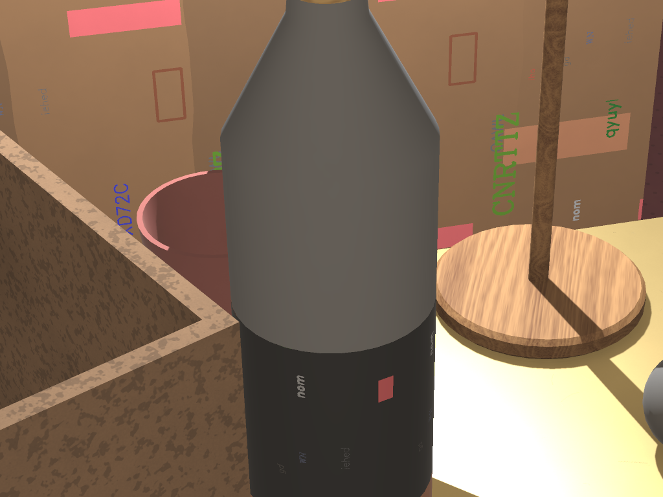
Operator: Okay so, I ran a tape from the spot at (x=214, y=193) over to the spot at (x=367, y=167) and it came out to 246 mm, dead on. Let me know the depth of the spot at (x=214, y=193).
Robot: 764 mm
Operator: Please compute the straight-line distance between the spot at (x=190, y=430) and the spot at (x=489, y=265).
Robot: 381 mm
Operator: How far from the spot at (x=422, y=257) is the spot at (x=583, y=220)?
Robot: 771 mm
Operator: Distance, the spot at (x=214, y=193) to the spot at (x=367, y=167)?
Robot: 246 mm
